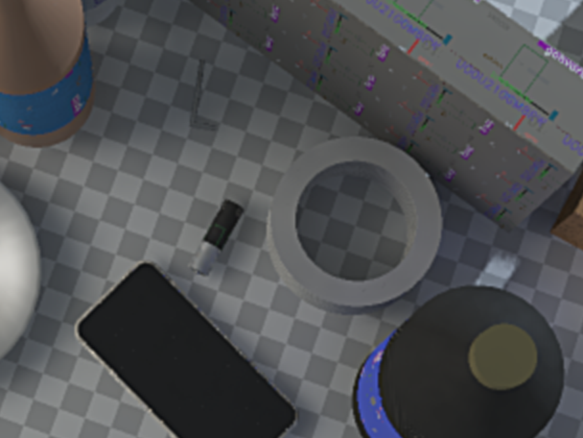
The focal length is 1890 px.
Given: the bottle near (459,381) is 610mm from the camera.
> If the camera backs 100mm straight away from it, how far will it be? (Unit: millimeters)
710mm
